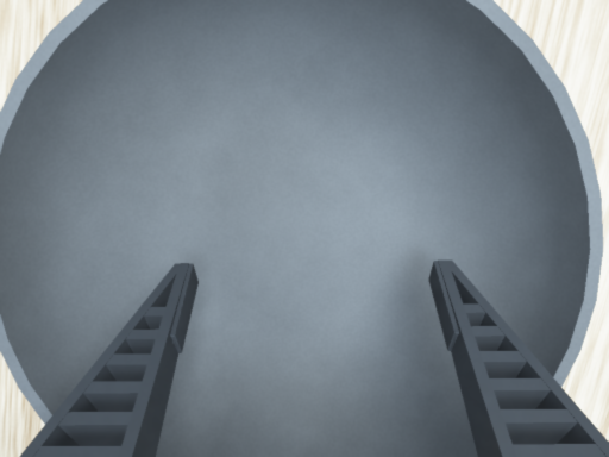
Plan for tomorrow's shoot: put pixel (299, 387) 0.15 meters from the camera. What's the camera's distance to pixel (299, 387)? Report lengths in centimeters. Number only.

13.7

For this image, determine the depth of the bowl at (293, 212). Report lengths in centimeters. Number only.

13.4

